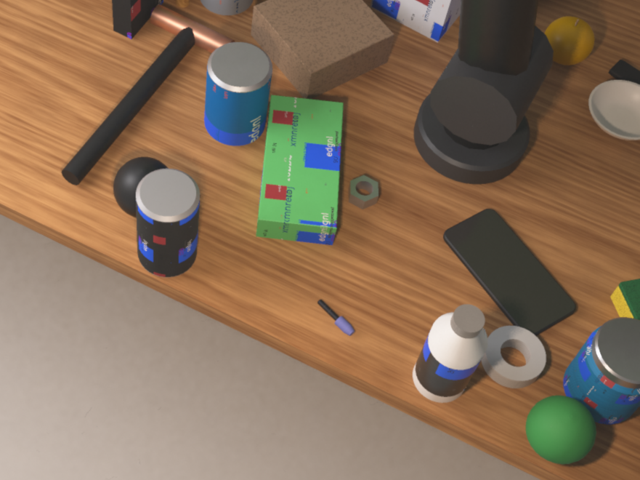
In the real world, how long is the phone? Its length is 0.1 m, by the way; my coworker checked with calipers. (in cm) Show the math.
Real span: about 10.0 cm (as stated)
There's nothing to calculate: the length is 10.0 cm.
